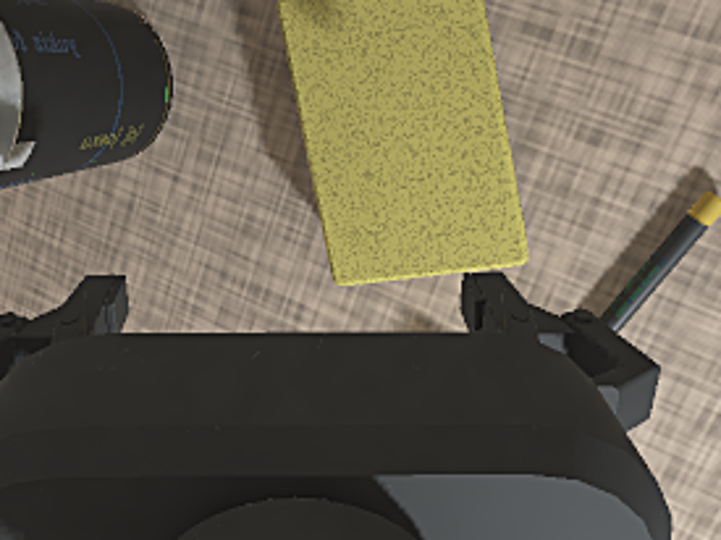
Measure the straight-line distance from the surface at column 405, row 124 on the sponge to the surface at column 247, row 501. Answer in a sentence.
A string stretched from the surface at column 405, row 124 on the sponge to the surface at column 247, row 501 would measure 16 centimeters.

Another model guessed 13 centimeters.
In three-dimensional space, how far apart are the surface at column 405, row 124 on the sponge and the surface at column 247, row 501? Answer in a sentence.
The distance from the surface at column 405, row 124 on the sponge to the surface at column 247, row 501 is 16 centimeters.

